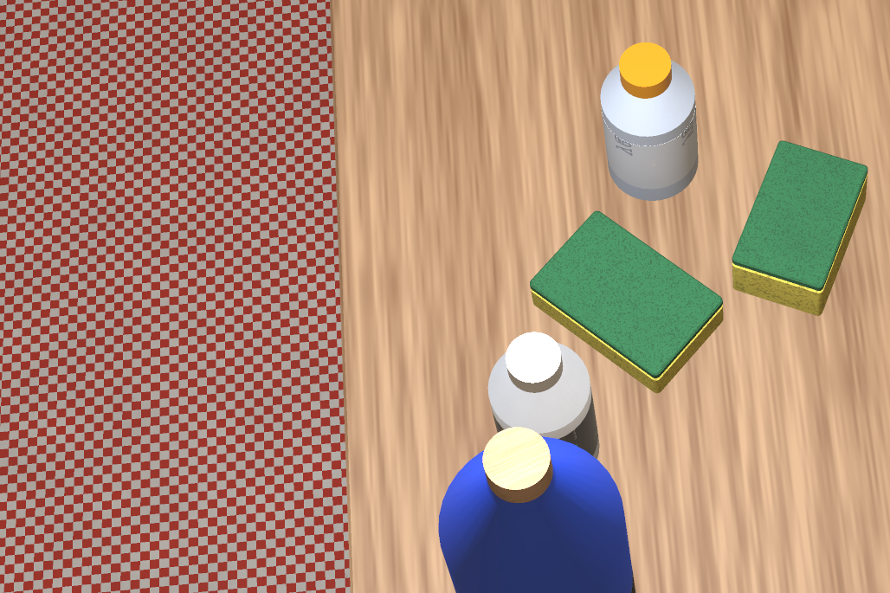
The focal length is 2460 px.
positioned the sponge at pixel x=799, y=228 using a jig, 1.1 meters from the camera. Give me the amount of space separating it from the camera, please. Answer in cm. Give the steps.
Depth = 110.0 cm (your figure)
There's nothing to calculate: the depth is 110.0 cm.
